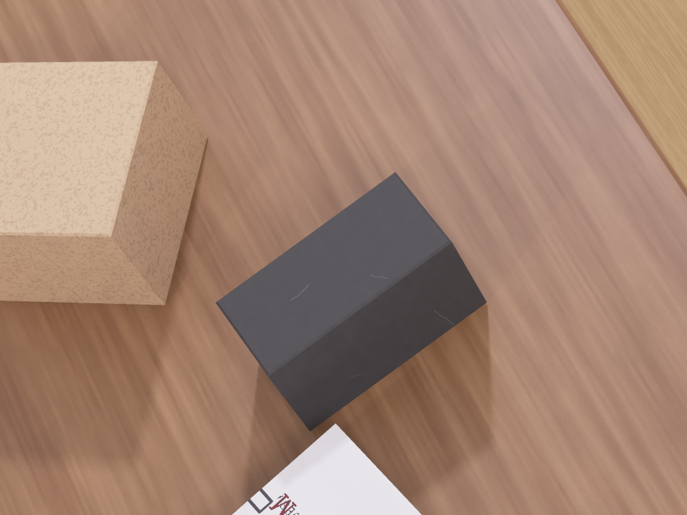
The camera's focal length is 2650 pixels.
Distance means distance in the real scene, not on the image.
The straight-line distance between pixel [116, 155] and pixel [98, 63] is 4.2 cm.
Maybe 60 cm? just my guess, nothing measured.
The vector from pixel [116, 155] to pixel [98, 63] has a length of 4.2 cm.
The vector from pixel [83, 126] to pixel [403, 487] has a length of 17.4 cm.
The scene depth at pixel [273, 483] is 87.3 cm.
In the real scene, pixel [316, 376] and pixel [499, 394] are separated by 6.2 cm, point to point.
